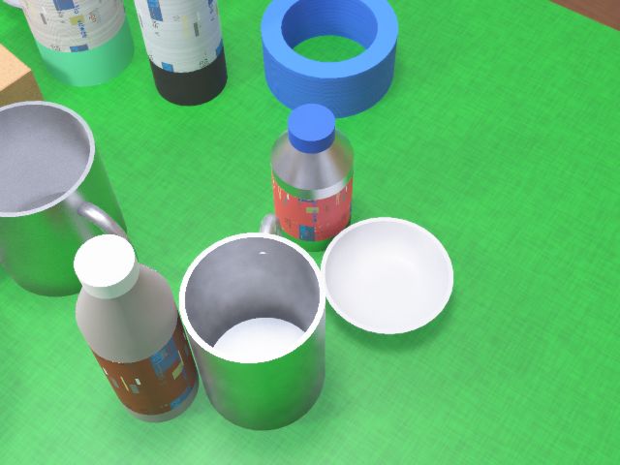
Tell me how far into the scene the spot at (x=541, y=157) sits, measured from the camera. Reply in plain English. That's 0.657 metres.
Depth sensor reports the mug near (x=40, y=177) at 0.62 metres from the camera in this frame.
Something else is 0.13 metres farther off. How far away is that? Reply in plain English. Going by the figure you gave, it's 0.75 metres.
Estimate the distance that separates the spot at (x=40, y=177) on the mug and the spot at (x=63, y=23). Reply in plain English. 0.12 metres
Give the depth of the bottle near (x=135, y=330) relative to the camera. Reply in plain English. 0.447 metres from the camera.
